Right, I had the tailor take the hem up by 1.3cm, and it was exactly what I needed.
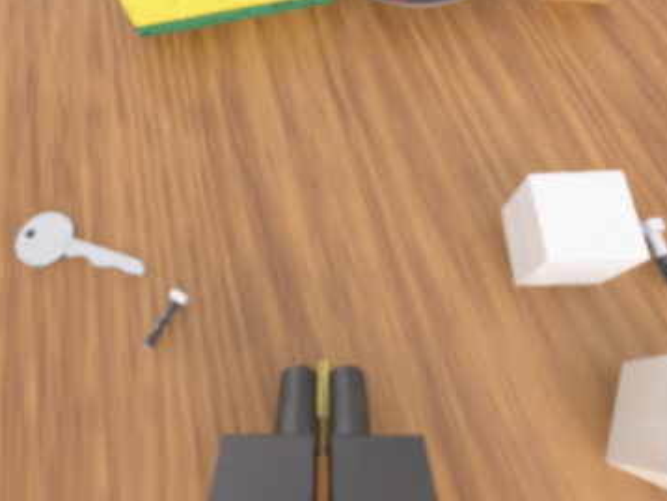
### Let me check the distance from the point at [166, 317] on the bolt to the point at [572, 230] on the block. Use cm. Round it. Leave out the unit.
14

